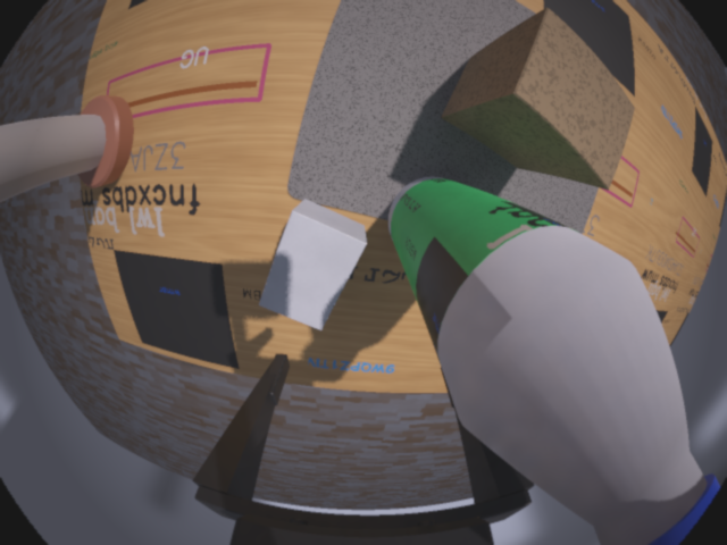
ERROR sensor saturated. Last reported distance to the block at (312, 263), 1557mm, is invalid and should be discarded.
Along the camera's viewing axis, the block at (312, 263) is 158mm out.
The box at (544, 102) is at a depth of 71mm.
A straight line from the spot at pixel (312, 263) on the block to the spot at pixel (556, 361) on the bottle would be 140mm long.
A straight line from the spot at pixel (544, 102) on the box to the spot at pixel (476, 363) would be 103mm long.
